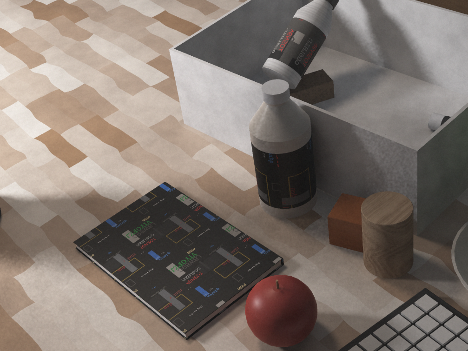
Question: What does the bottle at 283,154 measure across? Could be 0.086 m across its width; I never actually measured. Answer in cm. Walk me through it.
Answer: Distance from the camera ≈ 95.1 cm
Endpoints: (252, 152), (312, 144)
Size in pixels = √((312 - 252)² + (152 - 144)²) = 61 px
Focal length ≈ 850 px
Actual size = distance from the camera × size in pixels / focal length = 95.1 × 61 / 850 = 6.8 cm
